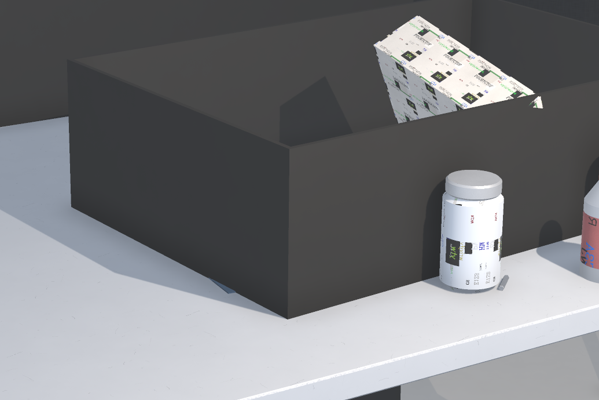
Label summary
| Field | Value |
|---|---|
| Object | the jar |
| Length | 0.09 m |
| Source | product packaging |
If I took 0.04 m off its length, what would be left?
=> 0.05 m
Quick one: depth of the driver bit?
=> 1.34 m
